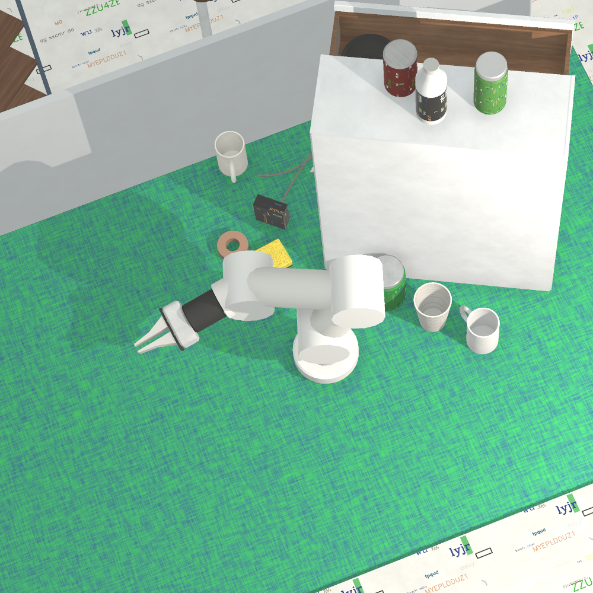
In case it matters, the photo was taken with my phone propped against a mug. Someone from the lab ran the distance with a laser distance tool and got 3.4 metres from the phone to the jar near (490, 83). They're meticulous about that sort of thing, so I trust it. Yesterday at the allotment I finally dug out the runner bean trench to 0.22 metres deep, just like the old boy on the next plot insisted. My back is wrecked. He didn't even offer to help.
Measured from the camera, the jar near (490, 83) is 3.4 metres away.
